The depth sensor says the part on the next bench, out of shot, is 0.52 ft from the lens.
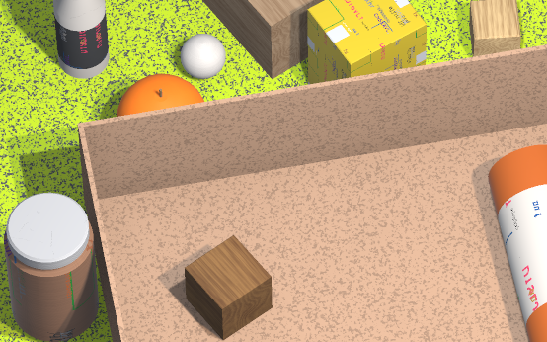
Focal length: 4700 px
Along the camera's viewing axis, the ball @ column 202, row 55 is 13.4 ft out.
